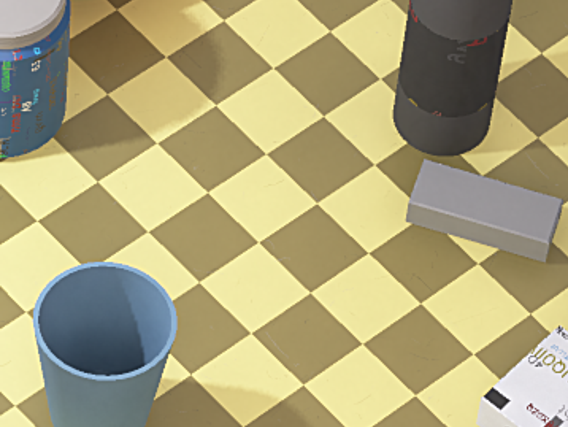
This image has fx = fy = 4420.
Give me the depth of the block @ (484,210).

2.64 m

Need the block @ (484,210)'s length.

0.09 m

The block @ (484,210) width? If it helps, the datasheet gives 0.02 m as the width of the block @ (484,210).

0.02 m

